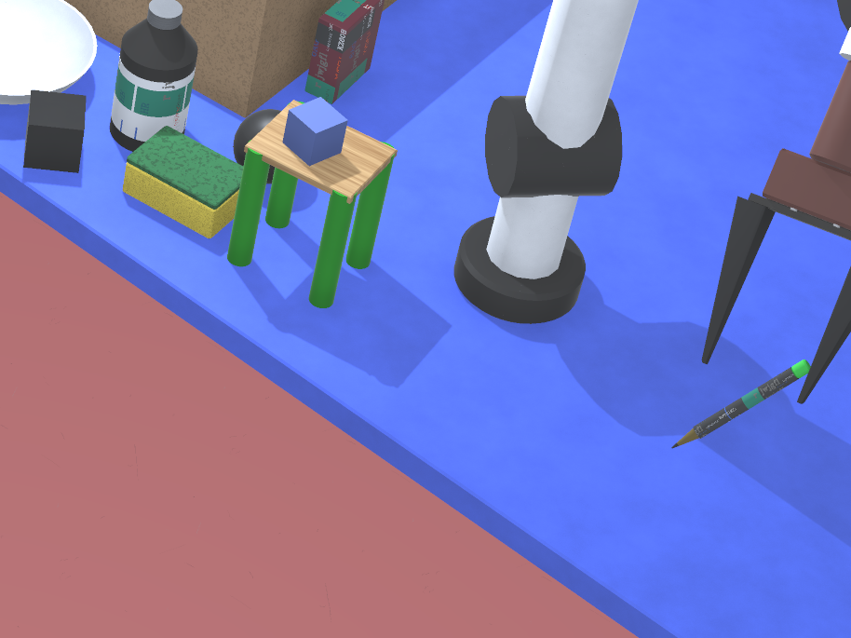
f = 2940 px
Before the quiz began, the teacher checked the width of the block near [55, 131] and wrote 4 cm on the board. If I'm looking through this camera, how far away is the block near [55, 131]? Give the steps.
Physical size = 4.0 cm (from the question)
Opposite edges: (26, 128), (82, 134)
Size in the image = √((82 − 26)² + (134 − 128)²) = 56 px
Depth = focal length × physical size / size in the image = 2940 × 4.0 / 56 = 210.0 cm
